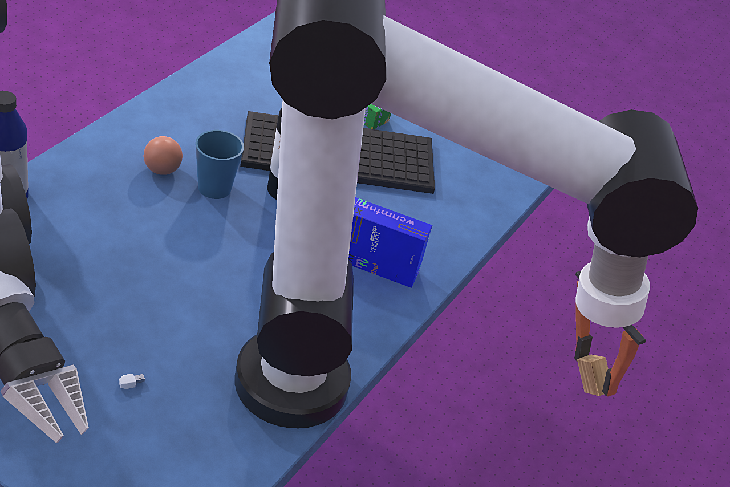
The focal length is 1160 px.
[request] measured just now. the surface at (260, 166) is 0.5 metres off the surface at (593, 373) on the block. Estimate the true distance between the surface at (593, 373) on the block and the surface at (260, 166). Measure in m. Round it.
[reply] 0.5 metres
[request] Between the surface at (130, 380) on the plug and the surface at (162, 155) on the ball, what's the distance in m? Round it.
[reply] 0.3 metres
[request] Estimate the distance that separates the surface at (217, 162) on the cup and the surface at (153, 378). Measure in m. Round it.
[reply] 0.3 metres
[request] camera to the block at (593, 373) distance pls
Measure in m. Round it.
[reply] 1.1 metres
